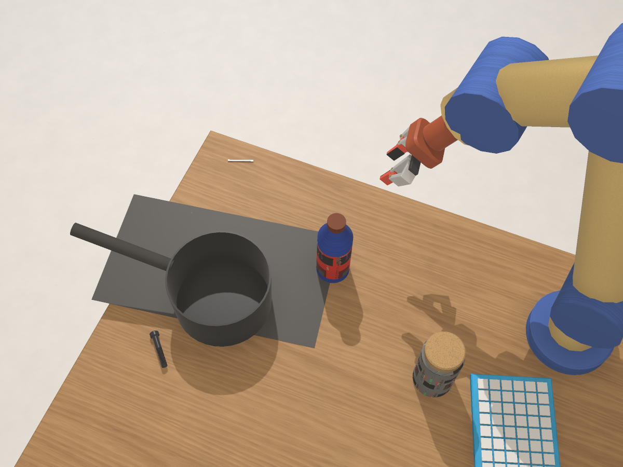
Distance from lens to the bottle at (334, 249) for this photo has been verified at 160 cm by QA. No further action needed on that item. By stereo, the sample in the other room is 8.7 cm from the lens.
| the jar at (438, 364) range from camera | 146.2 cm |
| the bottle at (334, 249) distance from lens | 160 cm |
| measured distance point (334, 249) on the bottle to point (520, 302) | 45.4 cm |
